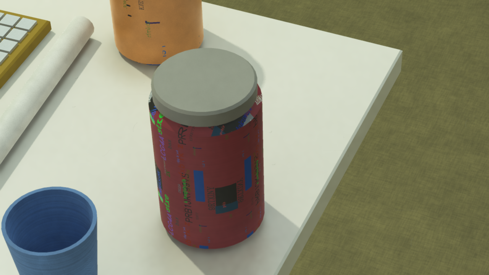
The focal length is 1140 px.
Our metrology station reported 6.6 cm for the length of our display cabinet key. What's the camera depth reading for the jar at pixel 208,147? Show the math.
Real size: about 16.5 cm
Opposite edges: (199, 48), (221, 247)
Size in pixels = sqrt((221 - 199)^2 + (247 - 48)^2) = 200 px
Distance from the camera = focal length * real size / size in pixels = 1140 * 16.5 / 200 = 94.0 cm
